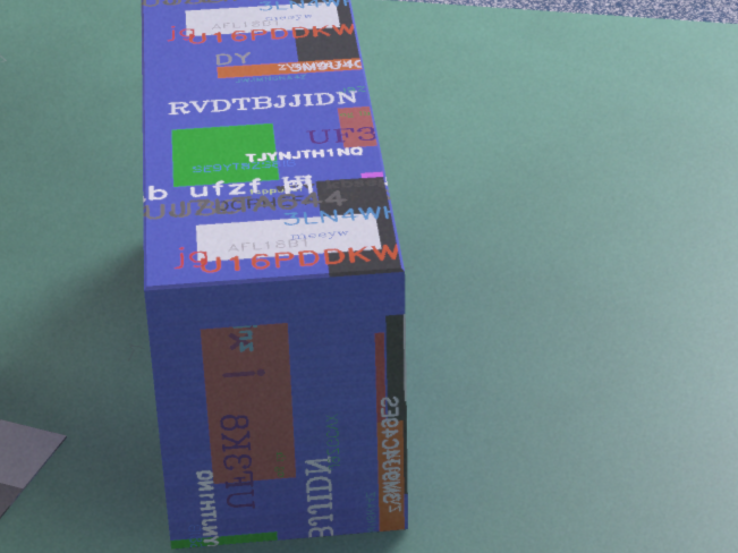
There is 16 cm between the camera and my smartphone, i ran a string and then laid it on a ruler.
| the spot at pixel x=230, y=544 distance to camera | 57.2 cm |
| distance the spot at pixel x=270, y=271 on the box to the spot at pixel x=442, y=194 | 21 cm |
